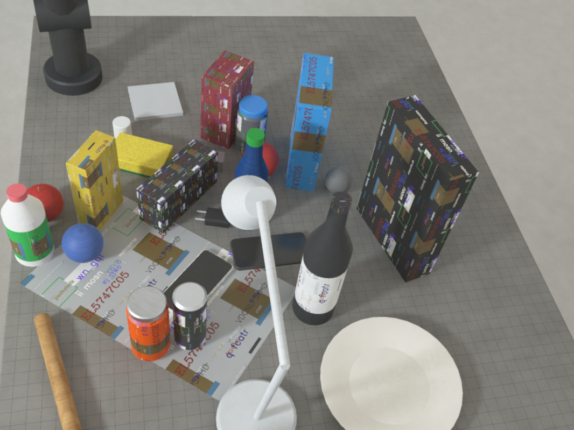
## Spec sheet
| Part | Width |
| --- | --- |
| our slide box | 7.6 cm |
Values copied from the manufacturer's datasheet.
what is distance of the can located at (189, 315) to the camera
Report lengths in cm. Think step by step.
True size ≈ 5.0 cm
Opposite edges: (173, 316), (206, 316)
Apparent size = 206 - 173 = 33 px
Focal length ≈ 660 px
Depth = focal length × true size / apparent size = 660 × 5.0 / 33 = 100.0 cm
